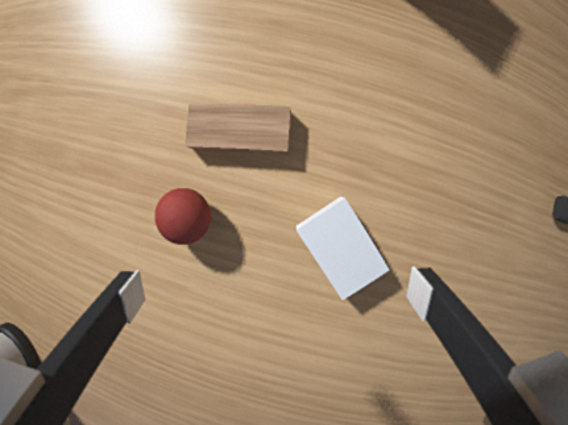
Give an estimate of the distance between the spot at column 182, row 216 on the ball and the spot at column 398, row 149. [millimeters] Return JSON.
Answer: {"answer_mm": 170}
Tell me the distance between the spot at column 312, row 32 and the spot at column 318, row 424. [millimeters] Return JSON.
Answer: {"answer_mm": 356}
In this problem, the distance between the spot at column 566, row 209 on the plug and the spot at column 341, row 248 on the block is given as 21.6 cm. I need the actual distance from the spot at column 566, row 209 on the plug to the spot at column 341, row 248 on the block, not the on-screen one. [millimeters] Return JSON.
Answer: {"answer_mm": 216}
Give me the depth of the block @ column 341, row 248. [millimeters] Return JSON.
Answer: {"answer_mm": 209}
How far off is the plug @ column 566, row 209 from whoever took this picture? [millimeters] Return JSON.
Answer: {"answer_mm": 204}
